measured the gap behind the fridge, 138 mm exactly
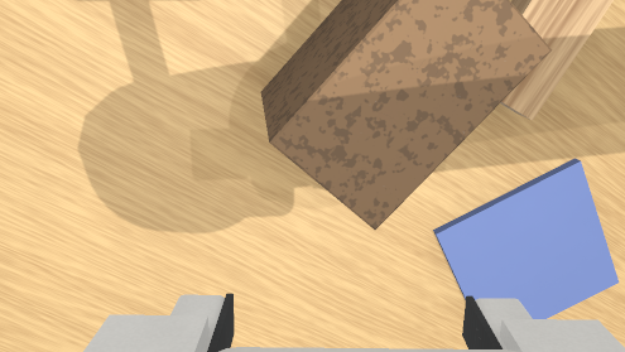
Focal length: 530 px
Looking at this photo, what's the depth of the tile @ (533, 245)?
288 mm
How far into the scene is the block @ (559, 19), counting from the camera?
235 mm
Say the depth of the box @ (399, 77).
164 mm
